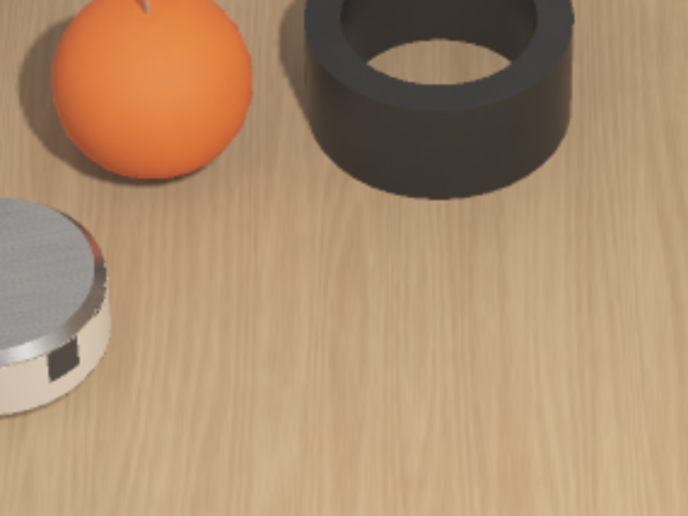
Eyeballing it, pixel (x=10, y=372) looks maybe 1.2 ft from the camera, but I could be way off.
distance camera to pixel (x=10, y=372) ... 4.5 ft
